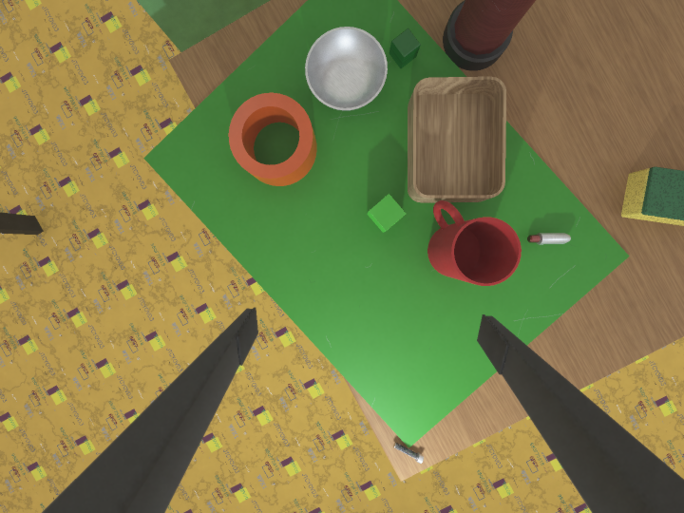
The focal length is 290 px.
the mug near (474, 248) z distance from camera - 16.7 in
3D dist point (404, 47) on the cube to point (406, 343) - 16.2 in
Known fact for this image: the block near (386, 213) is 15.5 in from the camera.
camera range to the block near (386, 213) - 15.5 in
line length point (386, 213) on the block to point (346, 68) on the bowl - 8.7 in
